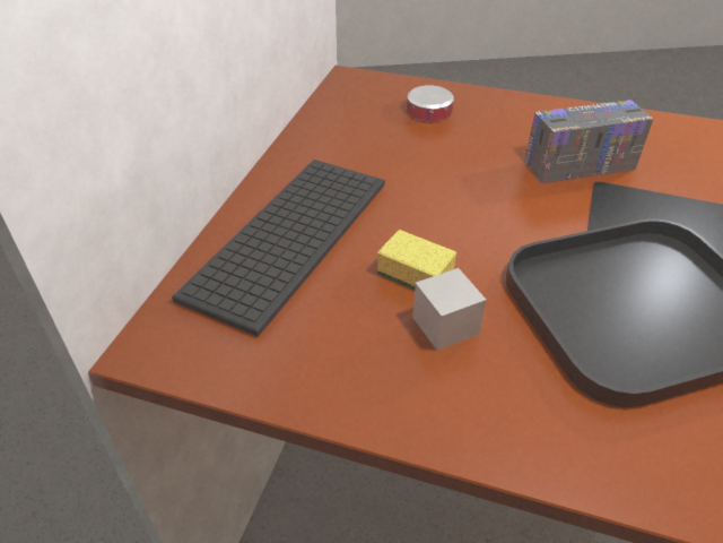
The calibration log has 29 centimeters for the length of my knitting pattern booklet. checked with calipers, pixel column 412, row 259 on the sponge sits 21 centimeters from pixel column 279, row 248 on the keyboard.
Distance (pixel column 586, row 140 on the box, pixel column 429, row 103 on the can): 33 centimeters
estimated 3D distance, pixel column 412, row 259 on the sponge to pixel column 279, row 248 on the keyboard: 21 centimeters
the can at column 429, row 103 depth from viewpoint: 126 centimeters
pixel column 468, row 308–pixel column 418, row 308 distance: 8 centimeters
